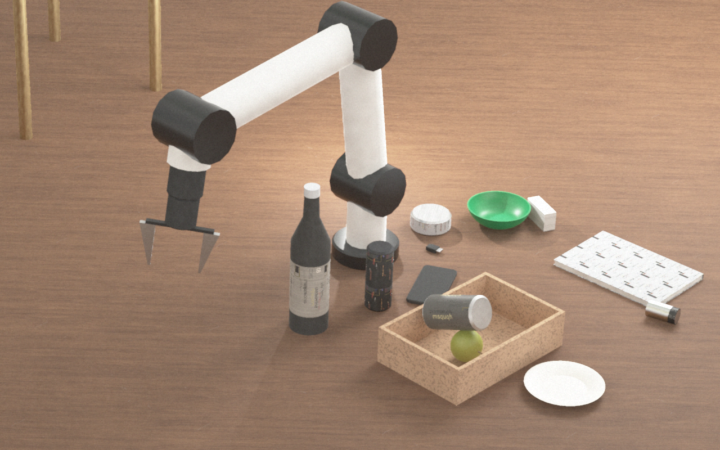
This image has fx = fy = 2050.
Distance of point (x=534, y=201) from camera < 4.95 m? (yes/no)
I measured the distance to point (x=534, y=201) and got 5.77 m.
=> no
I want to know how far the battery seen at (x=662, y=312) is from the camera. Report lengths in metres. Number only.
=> 5.31
